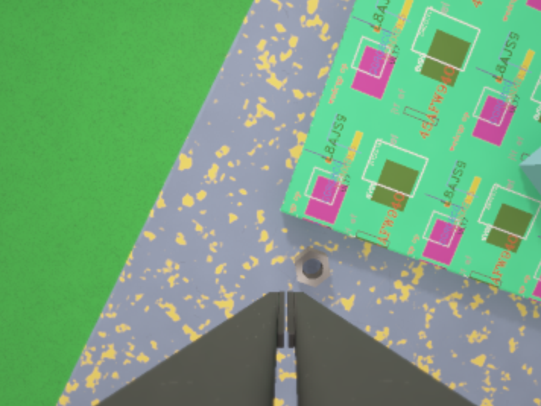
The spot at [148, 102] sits 98 centimetres from the camera.
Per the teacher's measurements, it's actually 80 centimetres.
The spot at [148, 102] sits 80 centimetres from the camera.
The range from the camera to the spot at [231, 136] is 13 centimetres.
